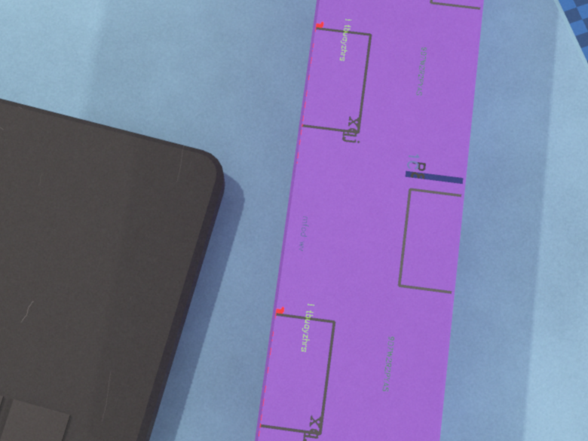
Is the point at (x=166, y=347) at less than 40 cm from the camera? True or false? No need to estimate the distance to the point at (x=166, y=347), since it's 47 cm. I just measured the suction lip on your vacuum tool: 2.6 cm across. false
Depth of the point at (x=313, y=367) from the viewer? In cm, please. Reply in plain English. The depth is 43 cm.
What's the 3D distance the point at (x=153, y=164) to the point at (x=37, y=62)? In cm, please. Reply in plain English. It comes to 7 cm.
